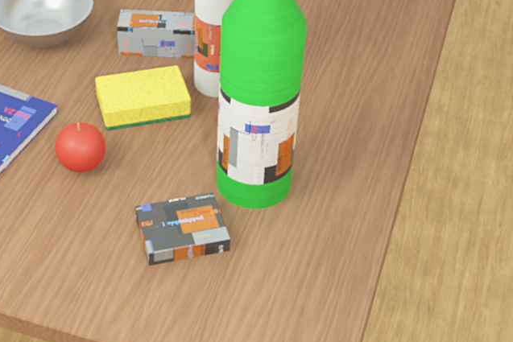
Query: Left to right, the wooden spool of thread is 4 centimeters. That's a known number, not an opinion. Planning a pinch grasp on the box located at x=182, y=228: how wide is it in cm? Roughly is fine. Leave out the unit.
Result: 9
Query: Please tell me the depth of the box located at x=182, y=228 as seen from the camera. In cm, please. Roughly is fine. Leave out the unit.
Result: 111
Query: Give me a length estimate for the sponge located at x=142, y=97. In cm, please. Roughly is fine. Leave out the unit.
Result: 11
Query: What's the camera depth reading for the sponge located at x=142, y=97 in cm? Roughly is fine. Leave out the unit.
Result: 126
